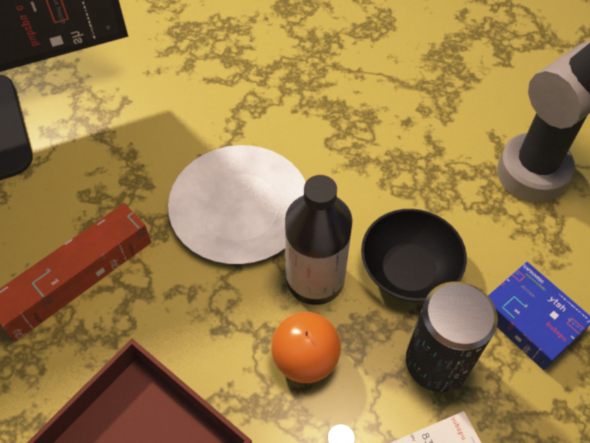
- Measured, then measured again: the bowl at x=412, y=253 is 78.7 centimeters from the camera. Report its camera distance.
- 78.7 centimeters
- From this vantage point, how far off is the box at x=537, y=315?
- approximately 72 centimeters
